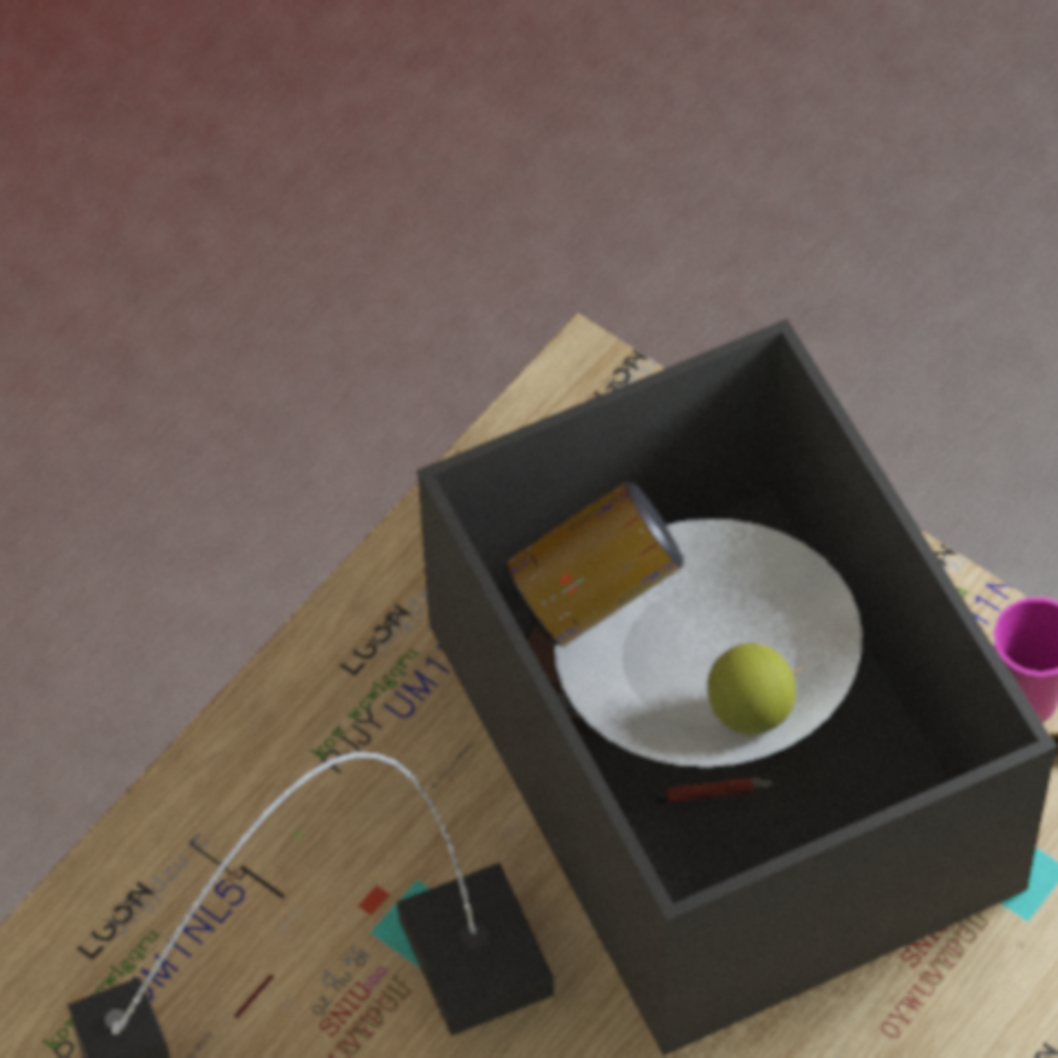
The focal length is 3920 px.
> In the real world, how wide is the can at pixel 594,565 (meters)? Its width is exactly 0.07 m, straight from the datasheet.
0.07 m
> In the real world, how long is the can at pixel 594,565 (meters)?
It's 0.11 m long.
